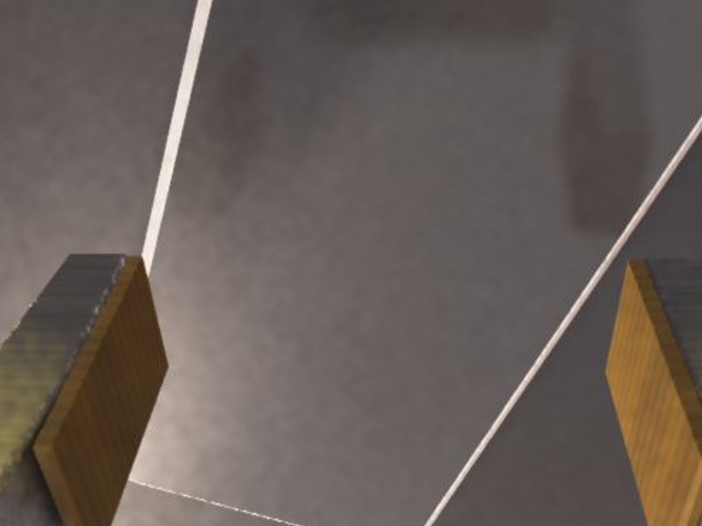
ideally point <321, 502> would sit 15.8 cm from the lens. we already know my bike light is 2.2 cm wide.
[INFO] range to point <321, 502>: 16.9 cm
